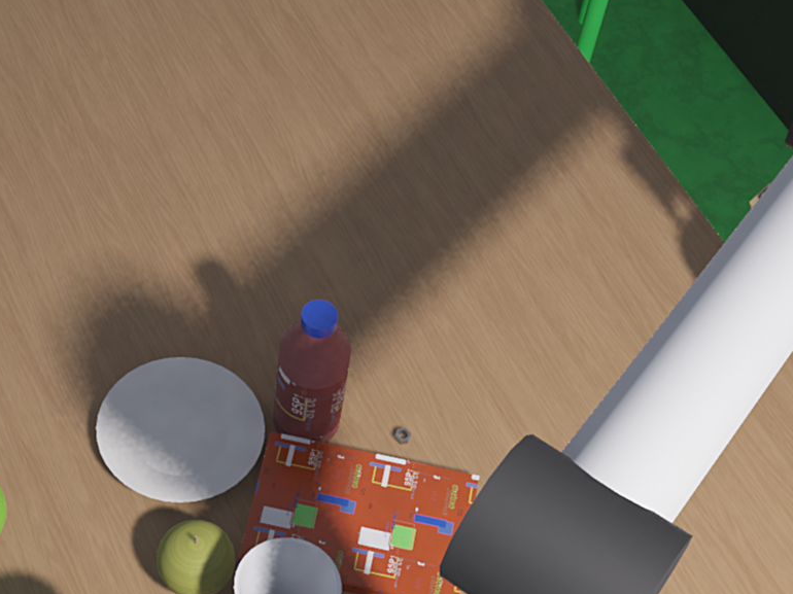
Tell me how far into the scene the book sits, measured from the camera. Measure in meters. About 1.42 m
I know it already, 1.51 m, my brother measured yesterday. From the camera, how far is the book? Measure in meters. 1.51 m
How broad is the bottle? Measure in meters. About 0.06 m
